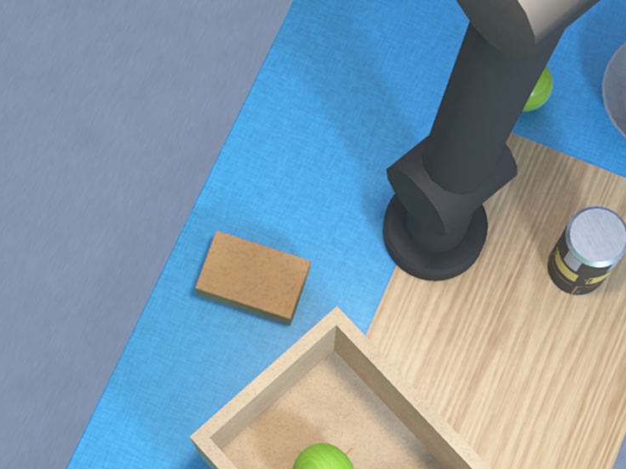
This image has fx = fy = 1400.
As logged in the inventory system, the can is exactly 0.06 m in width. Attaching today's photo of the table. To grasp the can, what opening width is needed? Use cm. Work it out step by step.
Physical size ≈ 6.0 cm (your figure)
No estimate is needed, so the answer is 6.0 cm.
